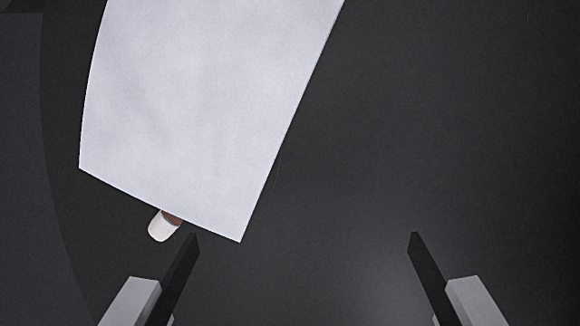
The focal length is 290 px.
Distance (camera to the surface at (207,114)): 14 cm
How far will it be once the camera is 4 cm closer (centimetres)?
10 cm

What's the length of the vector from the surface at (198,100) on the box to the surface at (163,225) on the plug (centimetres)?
approx. 9.9 cm

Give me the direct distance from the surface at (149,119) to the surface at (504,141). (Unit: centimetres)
approx. 23.1 cm

